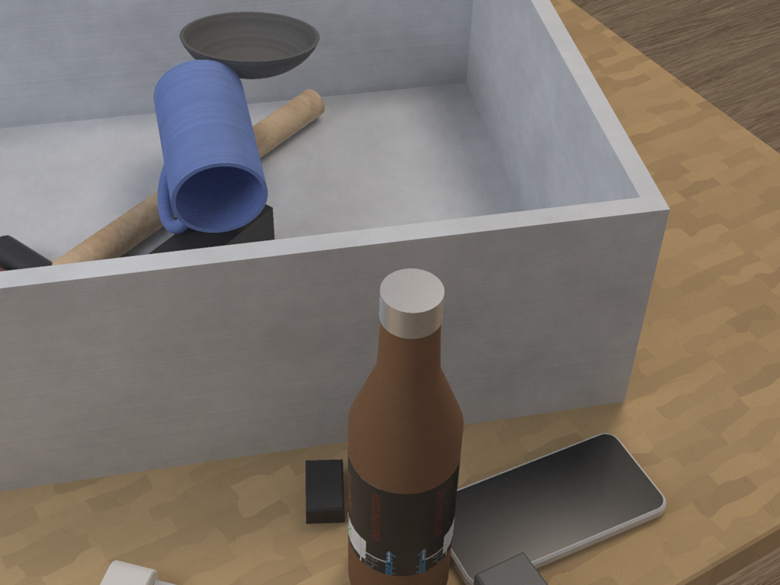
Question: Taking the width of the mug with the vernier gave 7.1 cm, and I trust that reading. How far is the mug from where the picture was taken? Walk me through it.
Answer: Actual size = 7.1 cm (as stated)
Endpoints: (162, 147), (256, 144)
Apparent size = sqrt((256 - 162)^2 + (147 - 144)^2) = 94 px
Focal length ≈ 1210 px
Distance from the camera = focal length * actual size / apparent size = 1210 * 7.1 / 94 = 91.4 cm
